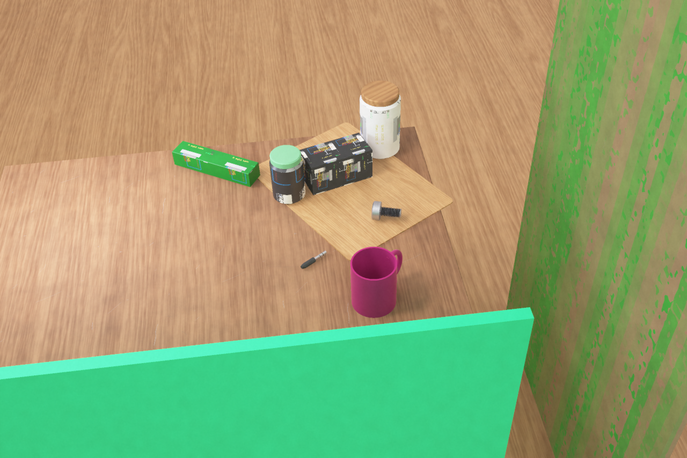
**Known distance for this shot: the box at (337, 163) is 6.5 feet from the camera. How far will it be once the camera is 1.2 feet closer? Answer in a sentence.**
It works out to 5.3 feet.

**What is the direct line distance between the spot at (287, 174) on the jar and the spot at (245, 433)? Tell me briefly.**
Straight line: 2.2 feet.

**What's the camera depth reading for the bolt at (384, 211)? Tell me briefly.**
Depth: 6.3 feet.

